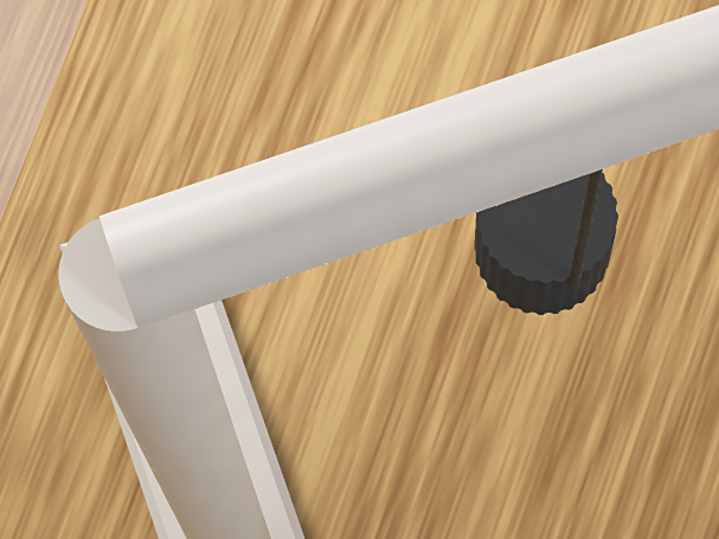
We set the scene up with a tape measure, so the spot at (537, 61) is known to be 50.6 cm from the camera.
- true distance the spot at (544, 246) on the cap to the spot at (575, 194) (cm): 0.8
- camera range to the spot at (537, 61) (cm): 50.6
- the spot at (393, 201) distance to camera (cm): 29.2
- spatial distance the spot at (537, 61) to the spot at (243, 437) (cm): 8.3
